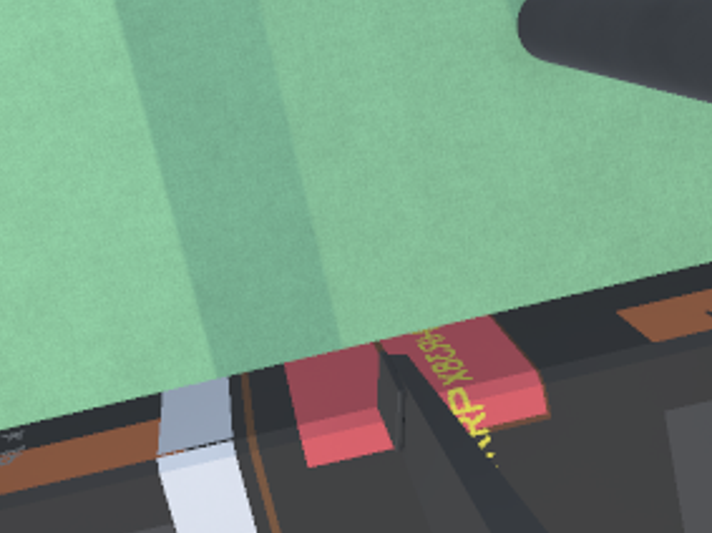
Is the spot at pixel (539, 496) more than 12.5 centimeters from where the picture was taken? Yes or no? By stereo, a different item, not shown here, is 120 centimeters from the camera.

yes

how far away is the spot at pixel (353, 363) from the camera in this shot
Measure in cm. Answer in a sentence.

The camera is separated from the spot at pixel (353, 363) by 18.4 centimeters.

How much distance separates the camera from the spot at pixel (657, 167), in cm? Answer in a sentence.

The spot at pixel (657, 167) sits 105.4 centimeters from the camera.

